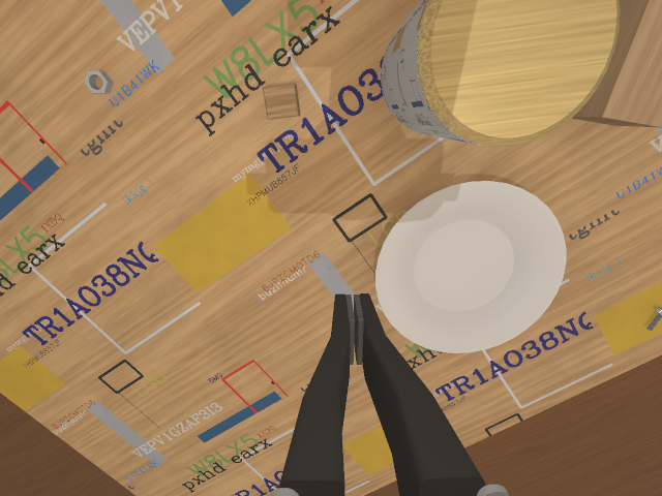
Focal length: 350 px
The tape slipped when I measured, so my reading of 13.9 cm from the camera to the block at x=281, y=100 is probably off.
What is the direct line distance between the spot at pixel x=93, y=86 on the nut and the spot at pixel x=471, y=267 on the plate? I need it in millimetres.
293 millimeters
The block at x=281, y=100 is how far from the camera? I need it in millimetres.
219 millimeters
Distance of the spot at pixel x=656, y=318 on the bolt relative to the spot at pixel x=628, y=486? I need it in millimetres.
2014 millimeters
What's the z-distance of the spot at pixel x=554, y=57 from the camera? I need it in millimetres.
129 millimeters
